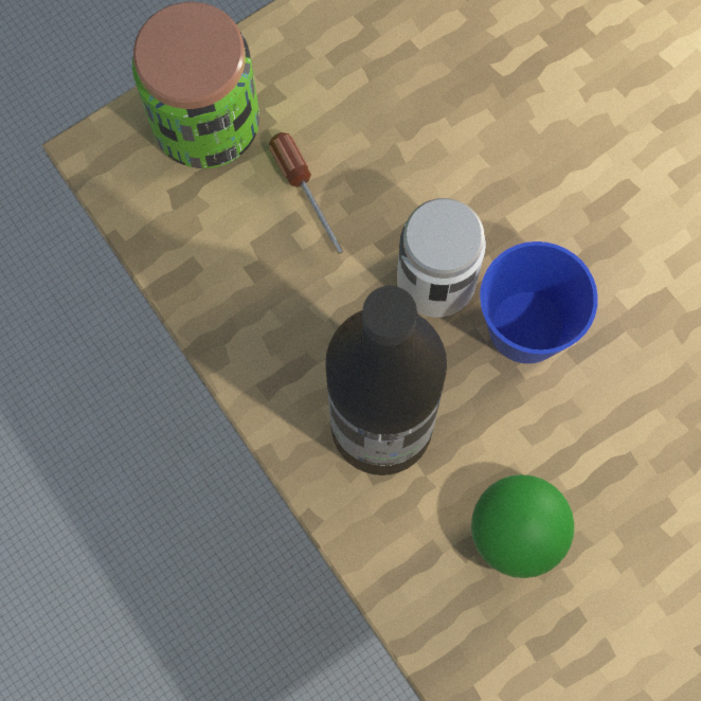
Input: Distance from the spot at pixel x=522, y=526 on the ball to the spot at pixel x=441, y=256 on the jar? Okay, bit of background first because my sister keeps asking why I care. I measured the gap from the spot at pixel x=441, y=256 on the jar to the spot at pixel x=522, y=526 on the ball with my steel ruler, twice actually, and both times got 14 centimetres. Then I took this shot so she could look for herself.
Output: 14 centimetres.
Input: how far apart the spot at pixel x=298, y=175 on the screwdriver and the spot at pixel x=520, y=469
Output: 20.4 centimetres.
